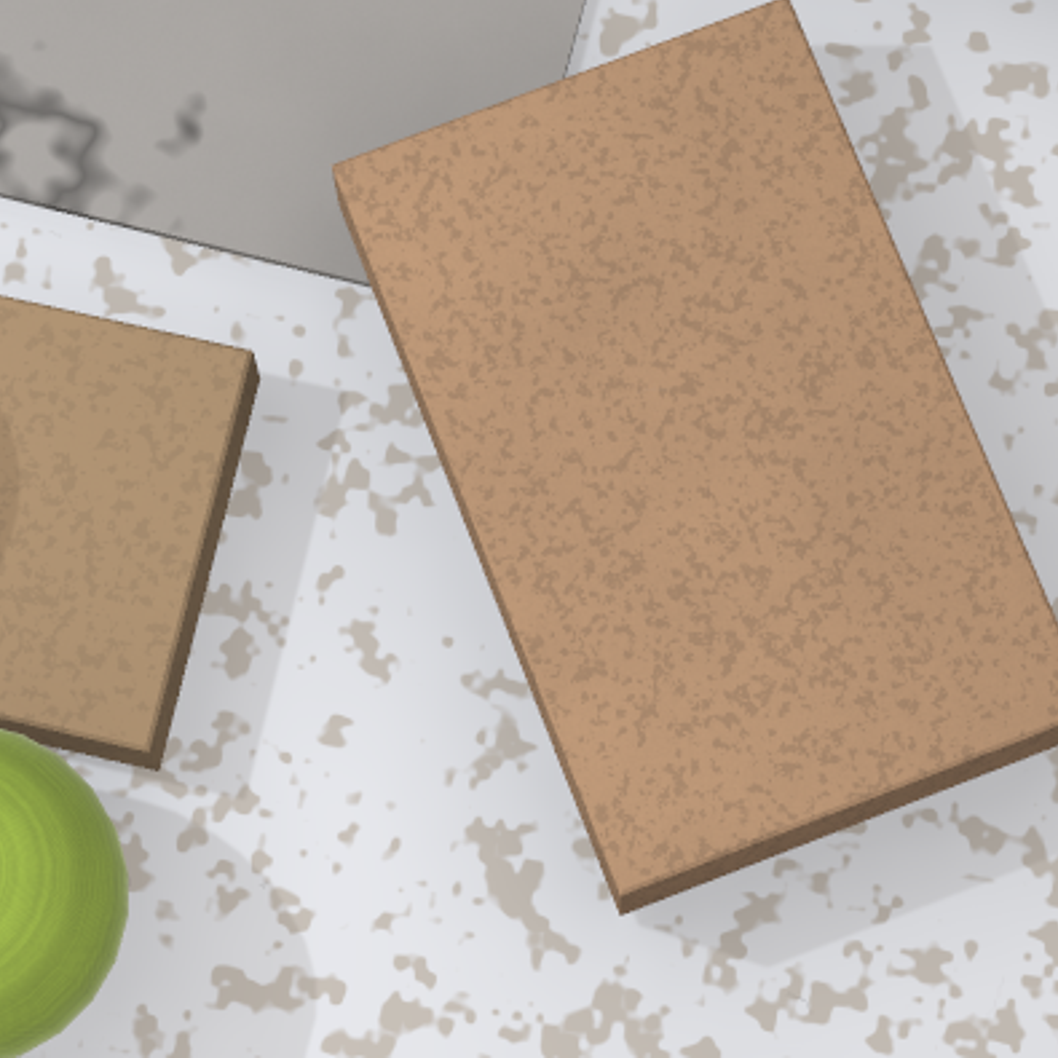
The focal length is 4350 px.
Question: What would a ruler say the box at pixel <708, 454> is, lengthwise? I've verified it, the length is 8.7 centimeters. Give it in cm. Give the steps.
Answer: True size ≈ 8.7 cm (given)
Answer: 8.7 cm
